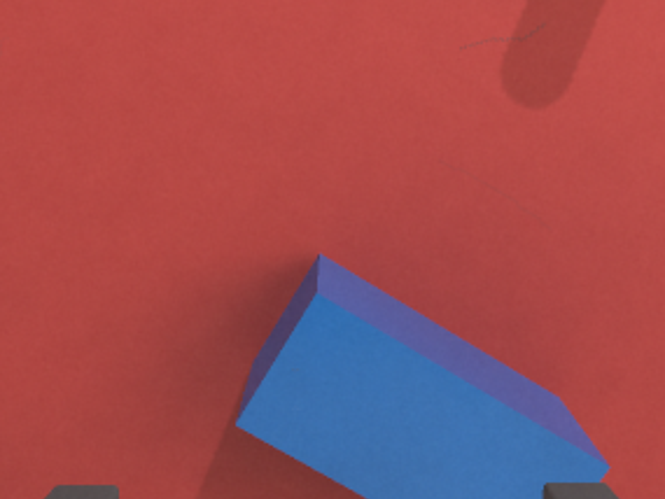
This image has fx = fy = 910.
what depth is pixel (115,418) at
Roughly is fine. around 23 centimetres
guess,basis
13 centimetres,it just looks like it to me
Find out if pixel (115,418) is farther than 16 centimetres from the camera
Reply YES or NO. YES
